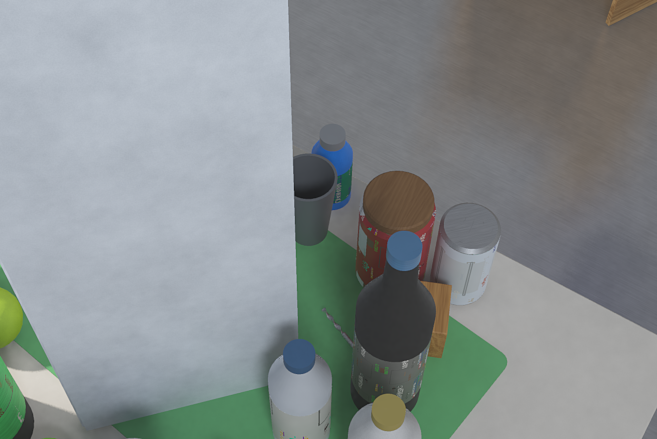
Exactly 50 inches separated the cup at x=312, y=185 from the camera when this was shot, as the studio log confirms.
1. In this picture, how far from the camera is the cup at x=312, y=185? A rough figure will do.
50 inches.
